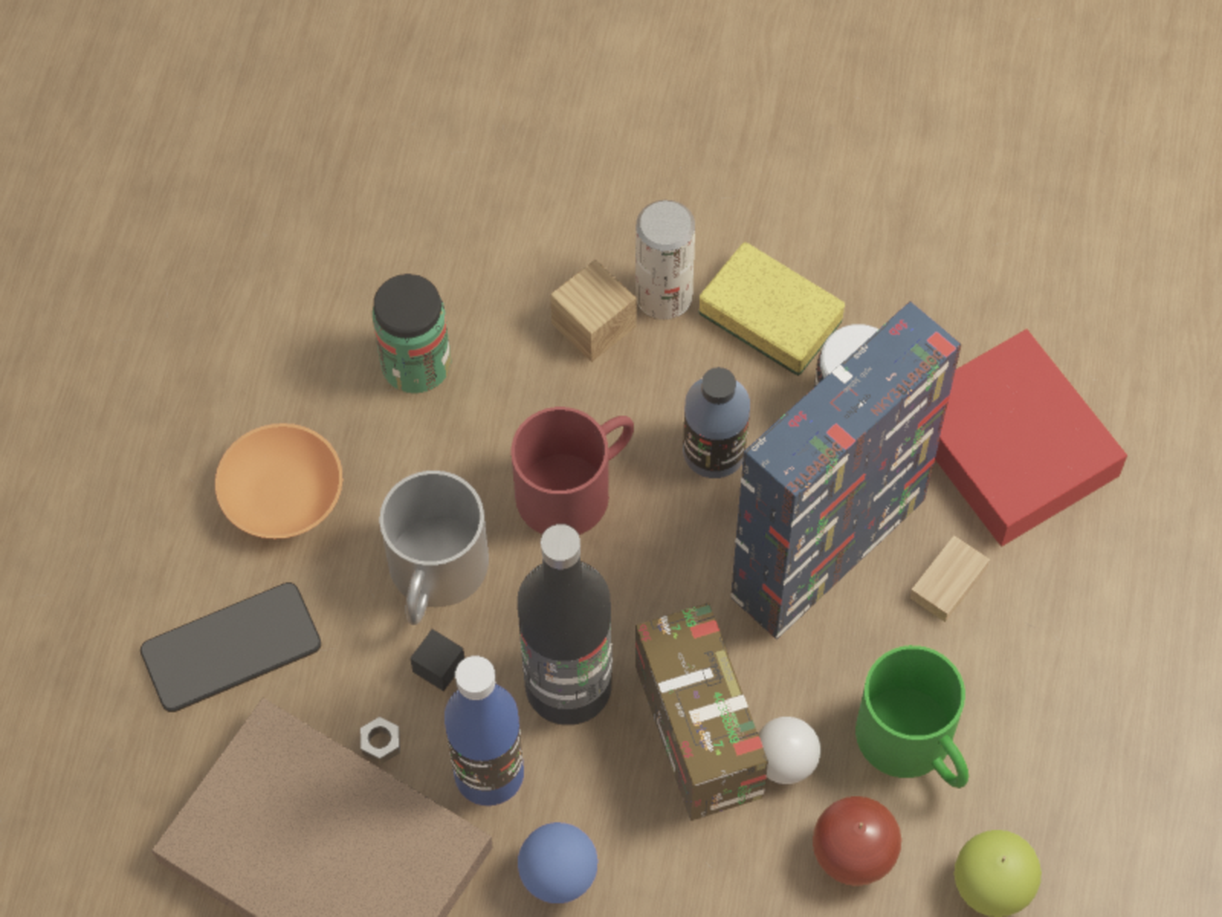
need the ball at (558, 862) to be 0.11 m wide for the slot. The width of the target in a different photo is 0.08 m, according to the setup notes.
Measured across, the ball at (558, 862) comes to 0.06 m.
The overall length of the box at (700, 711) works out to 0.17 m.
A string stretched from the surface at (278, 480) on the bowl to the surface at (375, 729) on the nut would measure 0.26 m.
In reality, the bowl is 0.11 m wide.
